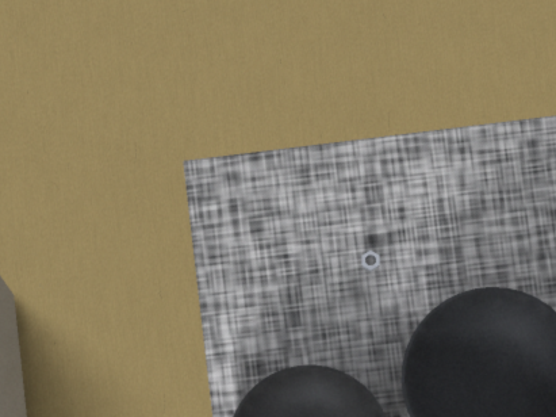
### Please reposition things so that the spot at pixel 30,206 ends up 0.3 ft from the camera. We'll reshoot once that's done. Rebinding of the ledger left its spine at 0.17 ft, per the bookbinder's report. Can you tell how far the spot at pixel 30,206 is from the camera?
12.2 ft

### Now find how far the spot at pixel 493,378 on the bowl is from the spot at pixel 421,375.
0.2 ft

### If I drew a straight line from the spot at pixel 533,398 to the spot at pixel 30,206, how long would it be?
3 ft

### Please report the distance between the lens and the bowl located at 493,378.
9.8 ft

